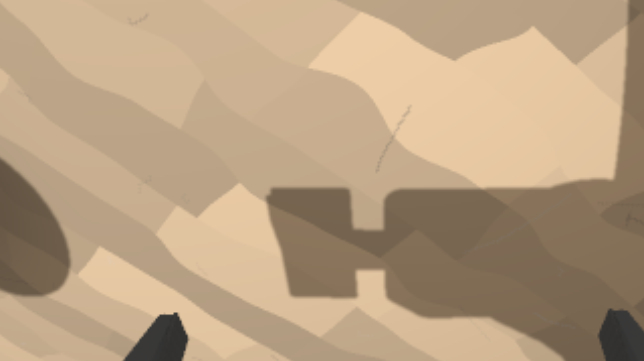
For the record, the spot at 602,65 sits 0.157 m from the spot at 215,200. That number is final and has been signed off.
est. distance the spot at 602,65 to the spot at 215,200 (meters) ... 0.157
